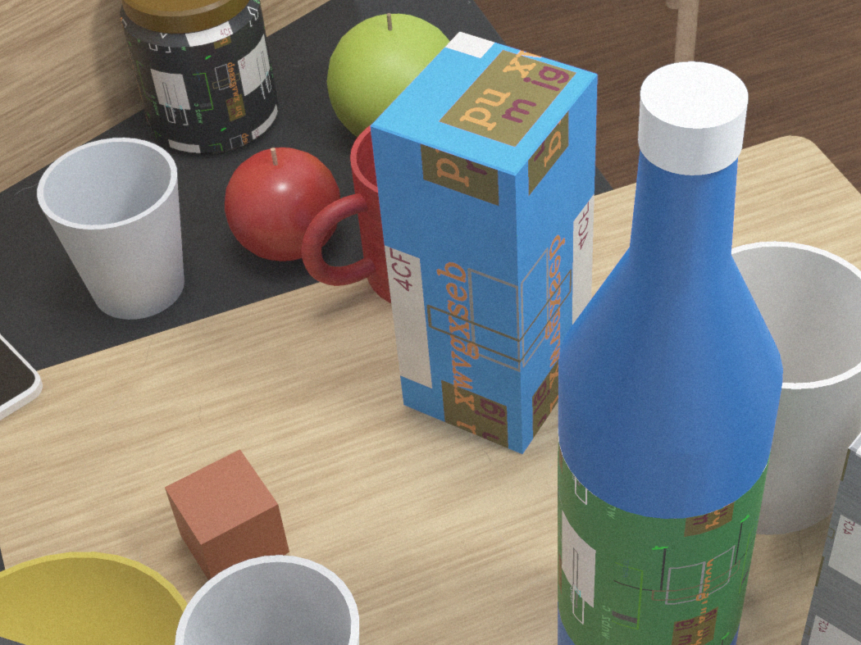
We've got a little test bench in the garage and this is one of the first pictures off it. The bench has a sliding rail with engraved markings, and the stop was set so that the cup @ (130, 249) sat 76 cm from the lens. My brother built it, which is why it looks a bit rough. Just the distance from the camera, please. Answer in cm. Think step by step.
Distance = 76.0 cm, as given
Answer: 76.0 cm
